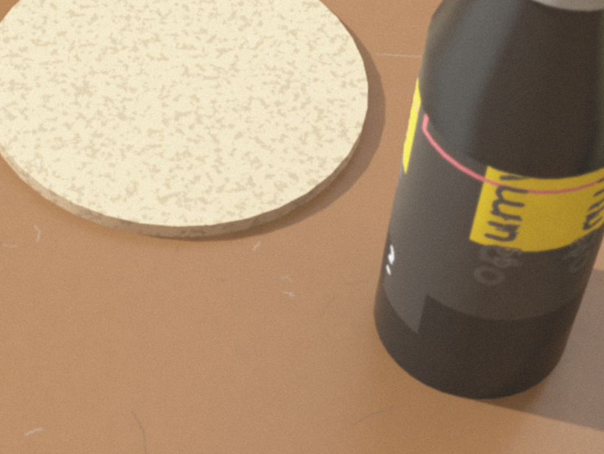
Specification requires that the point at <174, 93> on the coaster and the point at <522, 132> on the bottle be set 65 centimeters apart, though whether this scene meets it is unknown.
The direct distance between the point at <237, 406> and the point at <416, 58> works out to 11.9 centimeters.
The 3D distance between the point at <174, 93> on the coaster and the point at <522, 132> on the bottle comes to 13.2 centimeters.
